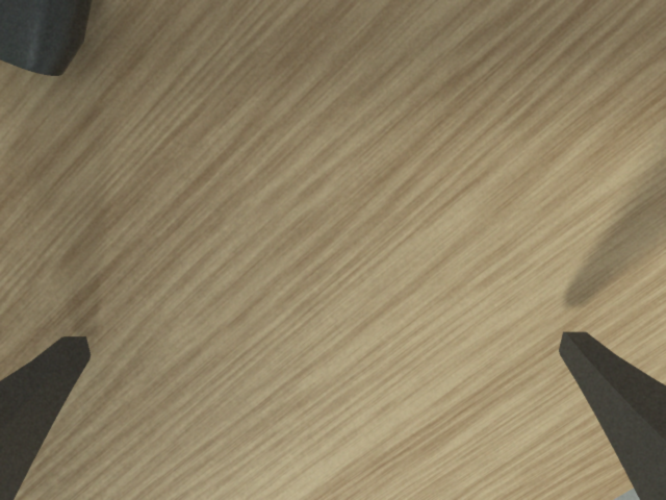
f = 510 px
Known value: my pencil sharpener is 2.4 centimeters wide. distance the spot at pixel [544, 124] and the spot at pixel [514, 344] It comes to 5.2 centimeters.
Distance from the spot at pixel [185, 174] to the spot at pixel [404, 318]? Somewhere around 5.7 centimeters.
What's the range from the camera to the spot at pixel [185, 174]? The spot at pixel [185, 174] sits about 9.9 centimeters away.
